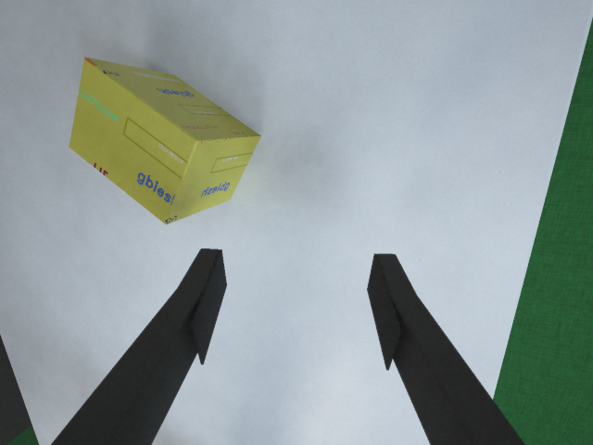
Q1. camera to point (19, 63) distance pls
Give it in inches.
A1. 10.4 inches

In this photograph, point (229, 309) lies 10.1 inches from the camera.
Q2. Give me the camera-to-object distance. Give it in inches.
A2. 10.1 inches

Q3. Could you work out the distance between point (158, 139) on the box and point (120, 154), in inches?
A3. 1.1 inches

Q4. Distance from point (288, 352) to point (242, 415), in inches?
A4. 4 inches

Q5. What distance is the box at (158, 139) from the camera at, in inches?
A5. 6 inches

